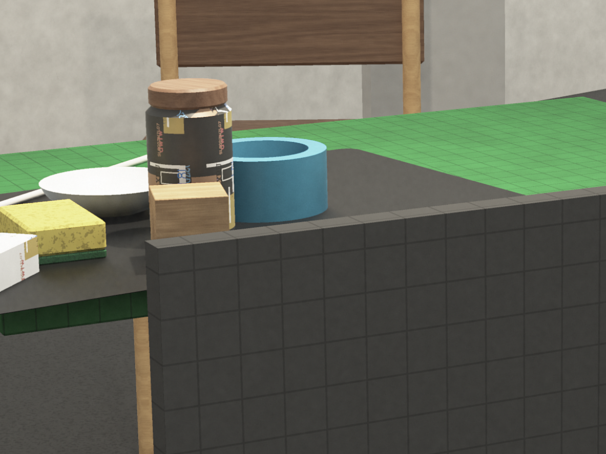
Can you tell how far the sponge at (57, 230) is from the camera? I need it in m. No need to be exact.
1.5
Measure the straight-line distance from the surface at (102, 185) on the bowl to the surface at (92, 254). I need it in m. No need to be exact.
0.2
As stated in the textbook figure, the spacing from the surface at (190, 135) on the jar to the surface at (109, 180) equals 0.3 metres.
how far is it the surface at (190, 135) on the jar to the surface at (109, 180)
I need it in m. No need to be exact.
0.3
